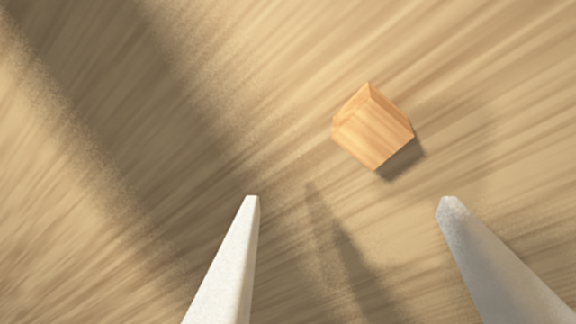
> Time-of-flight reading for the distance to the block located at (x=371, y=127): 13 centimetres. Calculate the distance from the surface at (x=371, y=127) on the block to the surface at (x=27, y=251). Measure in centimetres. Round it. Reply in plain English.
It comes to 30 centimetres.
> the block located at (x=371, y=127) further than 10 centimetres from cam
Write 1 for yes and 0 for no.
1
